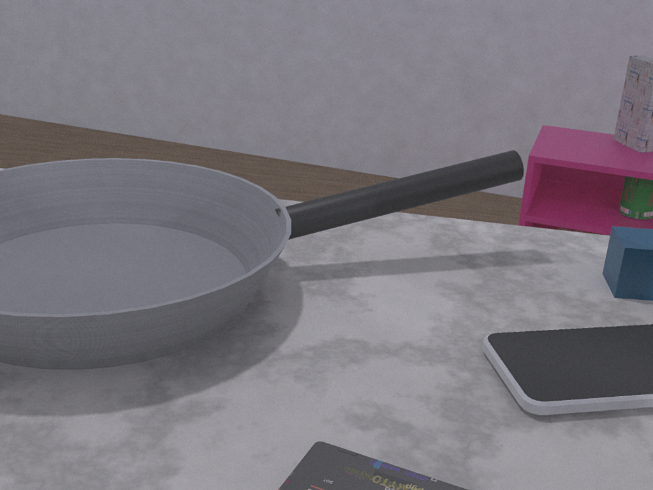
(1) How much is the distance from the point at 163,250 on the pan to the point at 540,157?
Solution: approx. 128.7 centimetres
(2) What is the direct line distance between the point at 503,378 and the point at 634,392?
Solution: approx. 6.6 centimetres
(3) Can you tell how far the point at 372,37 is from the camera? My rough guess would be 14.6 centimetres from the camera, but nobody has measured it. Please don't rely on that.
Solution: approx. 339.1 centimetres
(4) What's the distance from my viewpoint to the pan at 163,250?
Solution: approx. 56.8 centimetres
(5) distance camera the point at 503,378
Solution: approx. 44.2 centimetres
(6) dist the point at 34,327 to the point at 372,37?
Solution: approx. 313.2 centimetres
